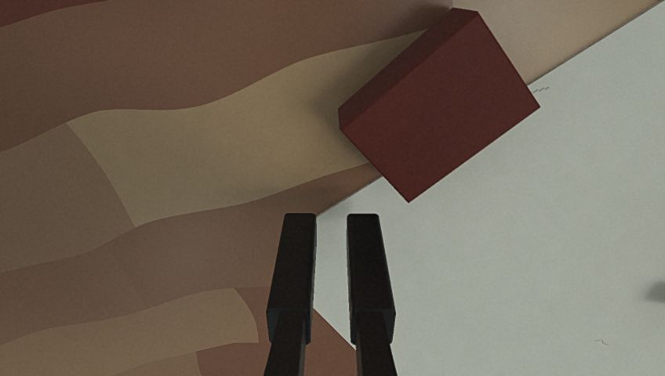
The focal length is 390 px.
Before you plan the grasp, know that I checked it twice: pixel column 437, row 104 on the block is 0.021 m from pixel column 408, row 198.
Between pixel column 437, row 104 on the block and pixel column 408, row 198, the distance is 0.021 m.
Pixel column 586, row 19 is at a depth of 0.084 m.
